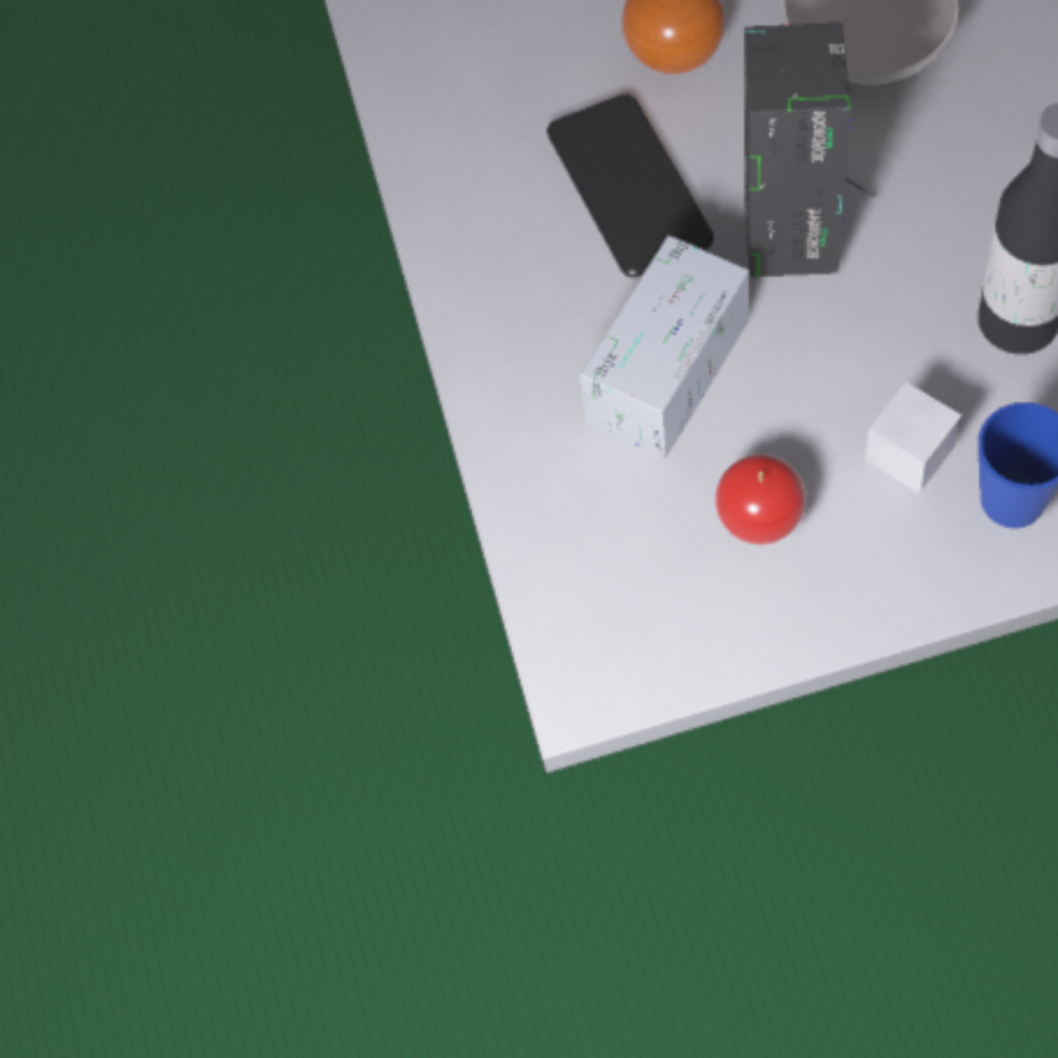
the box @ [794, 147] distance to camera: 1.32 meters
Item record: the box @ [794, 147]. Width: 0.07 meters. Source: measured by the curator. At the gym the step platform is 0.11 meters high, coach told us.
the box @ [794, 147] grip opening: 0.07 meters
